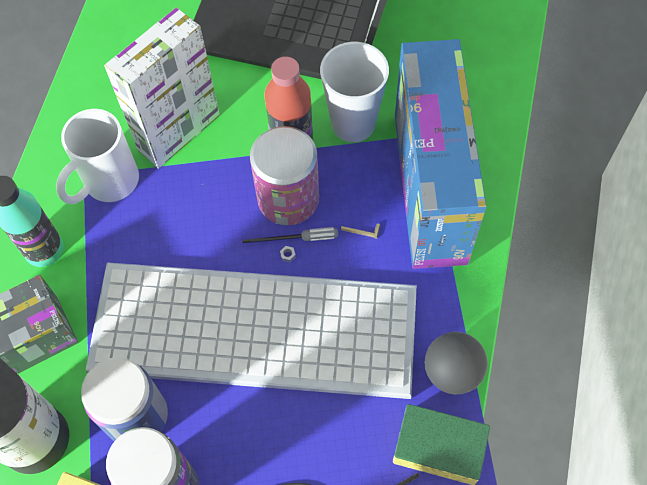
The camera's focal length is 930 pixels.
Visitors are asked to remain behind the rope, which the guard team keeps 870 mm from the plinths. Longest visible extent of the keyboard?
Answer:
About 357 mm.
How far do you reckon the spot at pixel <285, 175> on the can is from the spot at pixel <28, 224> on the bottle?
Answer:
My estimate is 281 mm.
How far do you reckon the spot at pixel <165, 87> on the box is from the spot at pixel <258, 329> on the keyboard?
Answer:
Around 289 mm.
